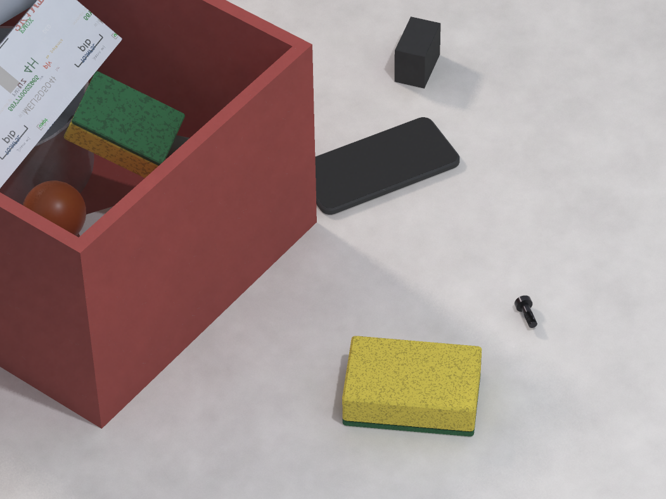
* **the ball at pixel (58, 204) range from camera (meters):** 2.3
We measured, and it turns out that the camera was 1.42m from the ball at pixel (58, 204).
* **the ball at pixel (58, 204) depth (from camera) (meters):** 1.42
